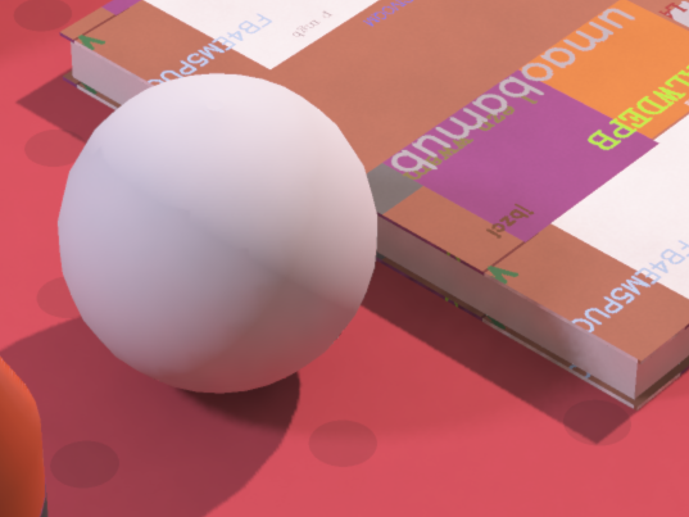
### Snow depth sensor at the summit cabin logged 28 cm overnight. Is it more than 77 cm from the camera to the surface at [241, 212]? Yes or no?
no

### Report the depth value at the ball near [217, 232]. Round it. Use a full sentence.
In camera coordinates, the ball near [217, 232] has a depth of 64 cm.

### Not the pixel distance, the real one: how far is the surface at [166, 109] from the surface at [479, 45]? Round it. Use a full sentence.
The direct distance between the surface at [166, 109] and the surface at [479, 45] works out to 13 cm.

